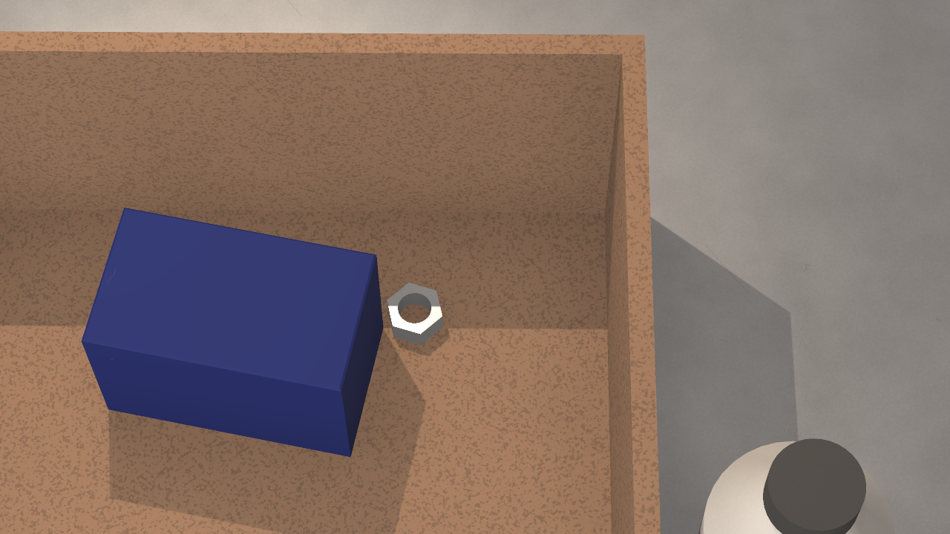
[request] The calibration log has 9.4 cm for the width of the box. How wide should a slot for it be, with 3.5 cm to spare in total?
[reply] 12.9 cm.
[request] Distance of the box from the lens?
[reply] 66.2 cm.
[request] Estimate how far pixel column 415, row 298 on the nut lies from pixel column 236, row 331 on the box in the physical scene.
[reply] 8.1 cm.
